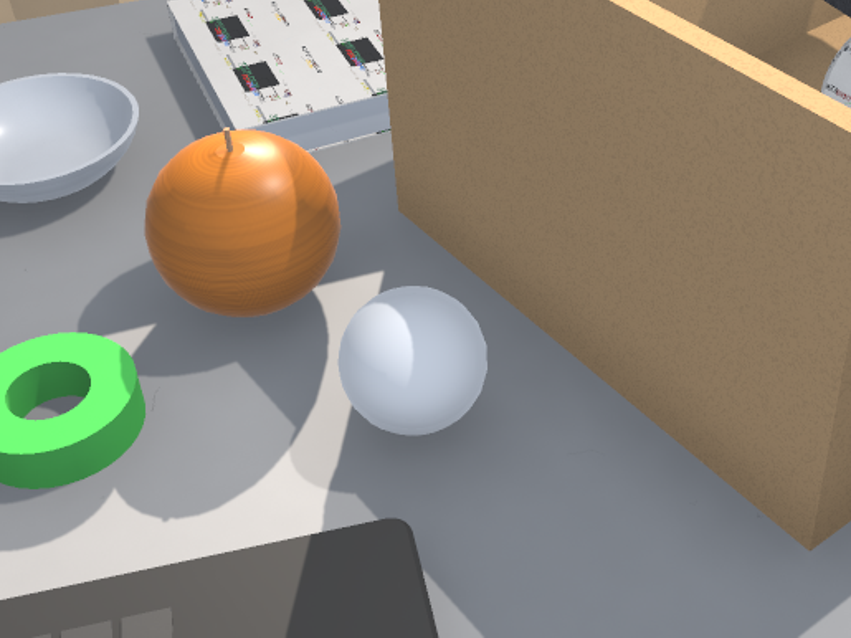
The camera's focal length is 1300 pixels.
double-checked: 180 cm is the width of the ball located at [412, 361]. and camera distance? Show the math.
180 cm can't be right, so I'll go by the picture.
True span ~ 5.5 cm
Endpoints: (360, 413), (465, 308)
Apparent span = sqrt((465 - 360)**2 + (413 - 308)**2) = 148 px
Depth = focal length * true span / apparent span = 1300 * 5.5 / 148 = 48.3 cm
